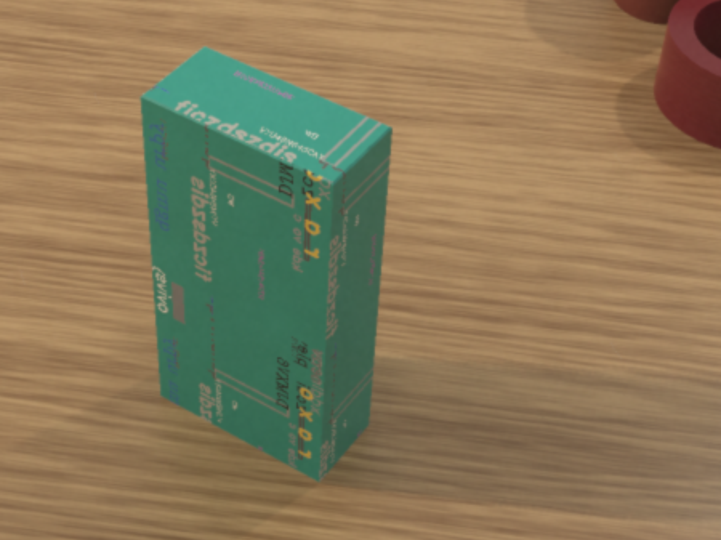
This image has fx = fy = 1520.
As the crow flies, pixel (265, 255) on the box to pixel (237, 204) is 2.5cm.
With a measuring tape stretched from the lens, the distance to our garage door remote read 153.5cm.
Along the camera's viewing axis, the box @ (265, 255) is 62.3cm out.
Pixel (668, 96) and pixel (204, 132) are 39.1cm apart.
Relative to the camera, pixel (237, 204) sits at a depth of 61.3cm.
